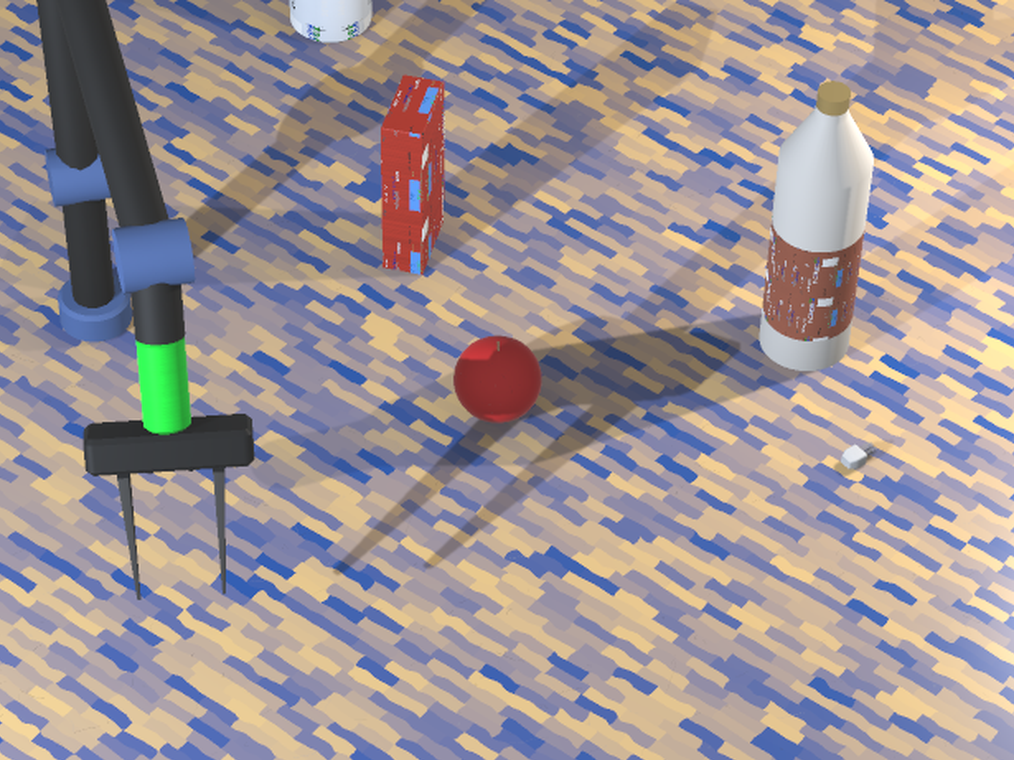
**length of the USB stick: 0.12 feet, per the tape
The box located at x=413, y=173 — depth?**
10.2 feet.

